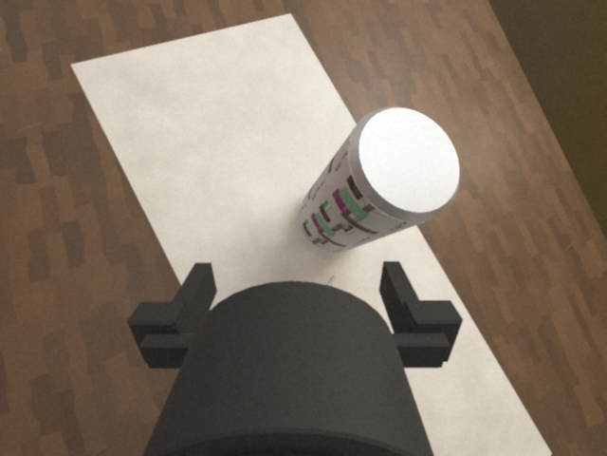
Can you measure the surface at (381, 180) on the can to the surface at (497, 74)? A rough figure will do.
14 in

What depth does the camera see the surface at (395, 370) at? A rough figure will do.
3 in

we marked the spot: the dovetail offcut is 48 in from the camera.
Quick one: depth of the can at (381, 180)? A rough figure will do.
5 in

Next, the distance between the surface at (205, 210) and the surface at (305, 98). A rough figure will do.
6 in

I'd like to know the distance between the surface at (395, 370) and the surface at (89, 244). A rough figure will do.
9 in

